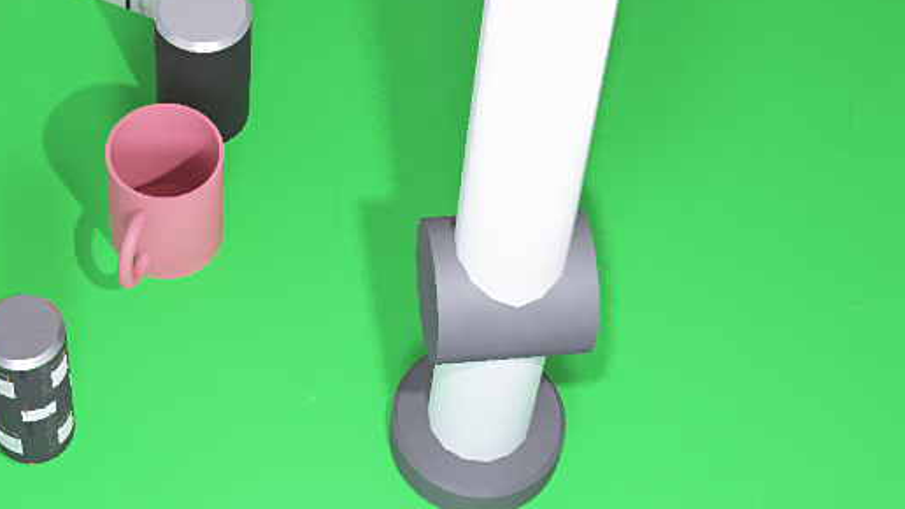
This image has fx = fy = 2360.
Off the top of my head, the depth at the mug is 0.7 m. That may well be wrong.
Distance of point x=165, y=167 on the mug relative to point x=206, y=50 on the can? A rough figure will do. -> approx 0.1 m
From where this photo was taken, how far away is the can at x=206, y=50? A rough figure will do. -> I'd say 1.6 m.
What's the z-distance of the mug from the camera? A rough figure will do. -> Around 1.6 m.
